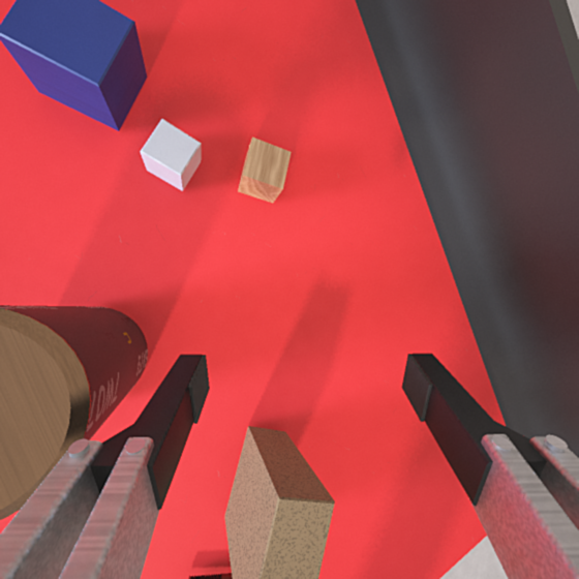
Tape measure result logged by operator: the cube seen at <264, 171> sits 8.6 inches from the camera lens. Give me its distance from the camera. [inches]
8.6
